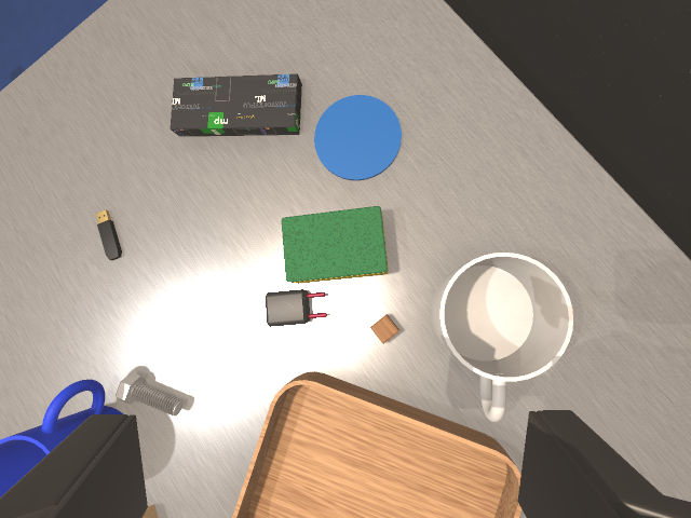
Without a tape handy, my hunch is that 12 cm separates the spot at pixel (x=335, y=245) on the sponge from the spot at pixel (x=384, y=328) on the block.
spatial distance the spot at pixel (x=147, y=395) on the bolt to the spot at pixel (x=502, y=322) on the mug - 33 cm.
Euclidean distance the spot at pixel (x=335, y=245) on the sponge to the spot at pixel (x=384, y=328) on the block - 9 cm.
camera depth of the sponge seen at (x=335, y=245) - 36 cm.
